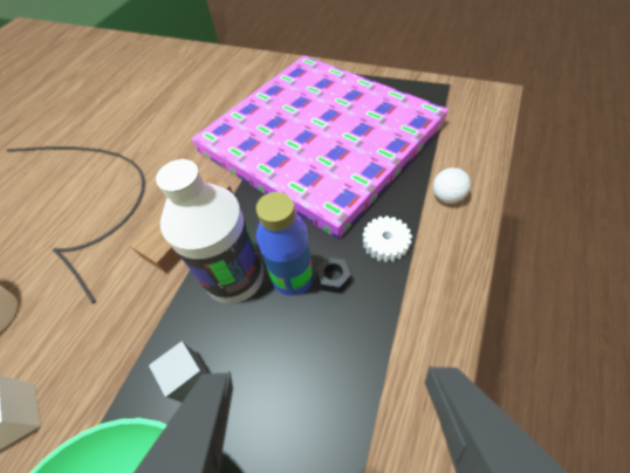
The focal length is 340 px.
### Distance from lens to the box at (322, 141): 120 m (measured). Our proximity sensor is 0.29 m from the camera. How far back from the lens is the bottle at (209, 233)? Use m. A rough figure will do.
I'd say 0.26 m.

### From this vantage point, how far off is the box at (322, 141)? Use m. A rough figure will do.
It looks closer to 0.45 m, so I'd double-check that 120 m.

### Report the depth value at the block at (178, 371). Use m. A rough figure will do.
About 0.28 m.

